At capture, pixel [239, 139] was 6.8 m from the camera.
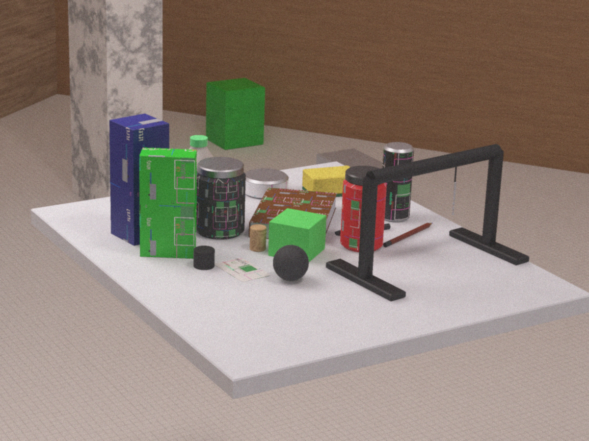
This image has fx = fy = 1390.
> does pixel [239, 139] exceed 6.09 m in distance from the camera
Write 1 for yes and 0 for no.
1
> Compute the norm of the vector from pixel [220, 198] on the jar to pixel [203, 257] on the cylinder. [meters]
Approximately 0.18 m
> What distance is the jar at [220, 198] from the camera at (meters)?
Approximately 2.83 m
